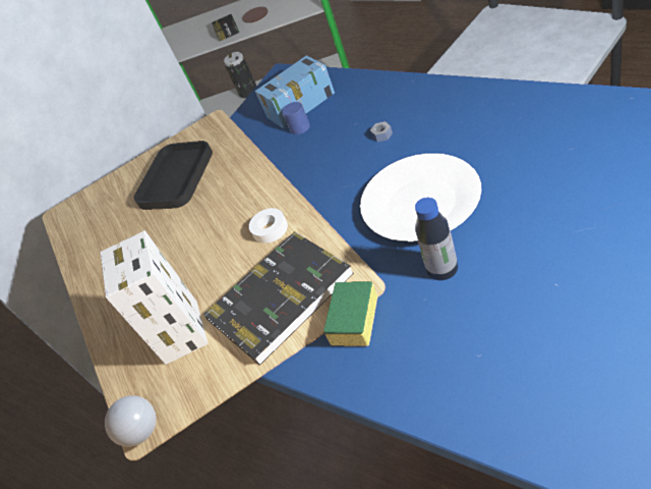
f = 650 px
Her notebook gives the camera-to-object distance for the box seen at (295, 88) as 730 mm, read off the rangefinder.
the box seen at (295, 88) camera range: 730 mm
